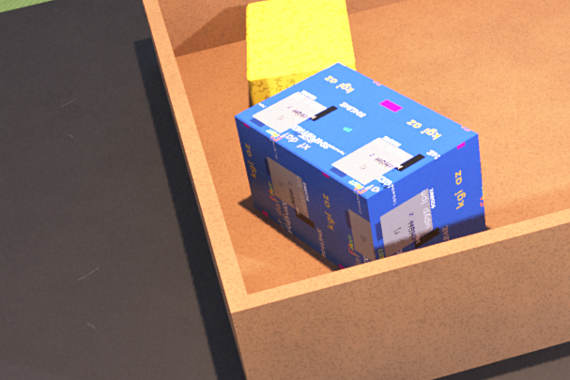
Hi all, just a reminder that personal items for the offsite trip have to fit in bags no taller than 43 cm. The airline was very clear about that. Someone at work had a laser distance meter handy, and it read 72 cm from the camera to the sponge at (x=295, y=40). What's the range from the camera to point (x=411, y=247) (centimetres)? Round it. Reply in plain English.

57 cm from the camera.

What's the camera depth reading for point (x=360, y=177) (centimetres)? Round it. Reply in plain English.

Depth: 55 cm.

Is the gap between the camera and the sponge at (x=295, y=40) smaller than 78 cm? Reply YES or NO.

YES

